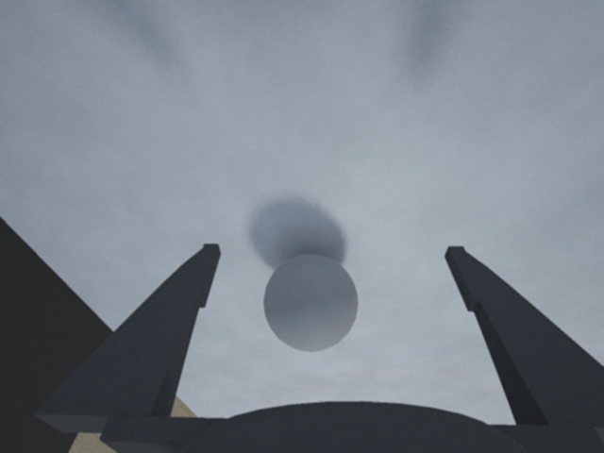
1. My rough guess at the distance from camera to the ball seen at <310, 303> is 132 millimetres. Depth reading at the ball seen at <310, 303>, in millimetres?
191 millimetres
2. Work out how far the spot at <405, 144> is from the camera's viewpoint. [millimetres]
178 millimetres
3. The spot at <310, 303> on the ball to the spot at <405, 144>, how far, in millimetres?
108 millimetres
